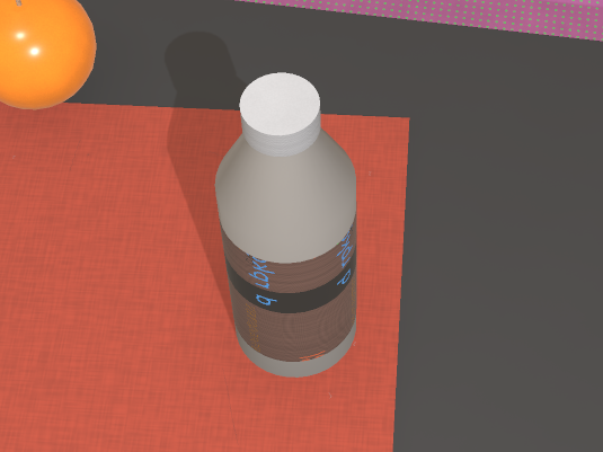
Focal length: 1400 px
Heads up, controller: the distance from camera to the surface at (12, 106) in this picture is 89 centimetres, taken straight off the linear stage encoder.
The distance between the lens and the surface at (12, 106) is 89 centimetres.
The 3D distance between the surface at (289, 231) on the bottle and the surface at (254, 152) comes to 4.3 centimetres.
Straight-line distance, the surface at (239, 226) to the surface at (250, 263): 2.9 centimetres.
